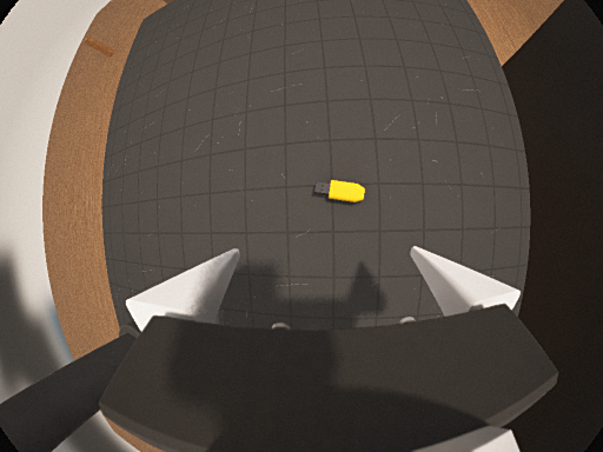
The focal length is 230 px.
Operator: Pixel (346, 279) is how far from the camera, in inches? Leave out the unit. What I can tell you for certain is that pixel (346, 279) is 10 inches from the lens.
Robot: 10
